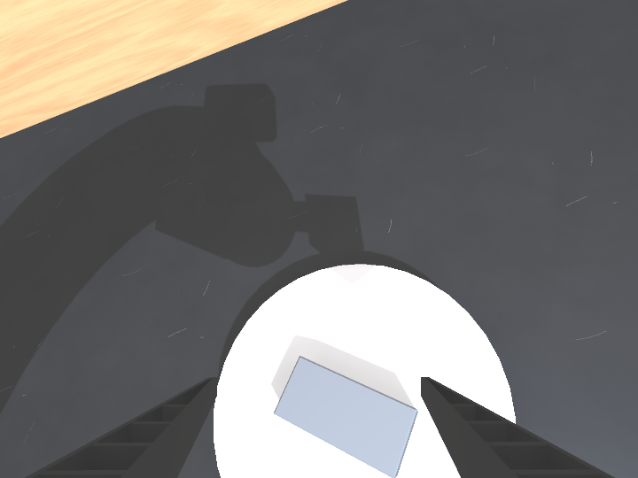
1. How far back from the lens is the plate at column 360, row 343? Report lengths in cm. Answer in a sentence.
The distance between the lens and the plate at column 360, row 343 is 25 cm.
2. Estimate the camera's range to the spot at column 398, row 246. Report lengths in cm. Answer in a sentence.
In camera coordinates, the spot at column 398, row 246 has a depth of 28 cm.
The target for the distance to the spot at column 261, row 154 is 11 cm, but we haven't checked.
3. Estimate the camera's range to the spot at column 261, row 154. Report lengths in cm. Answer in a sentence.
The camera depth at the spot at column 261, row 154 is 36 cm.
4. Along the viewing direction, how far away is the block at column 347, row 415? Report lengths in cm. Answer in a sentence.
Along the camera's viewing axis, the block at column 347, row 415 is 21 cm out.
